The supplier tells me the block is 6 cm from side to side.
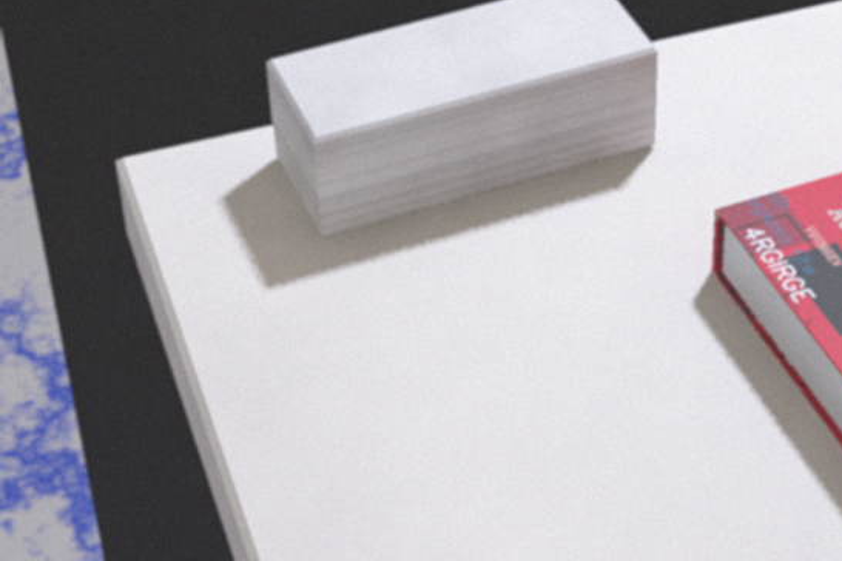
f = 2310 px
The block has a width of 6 cm.
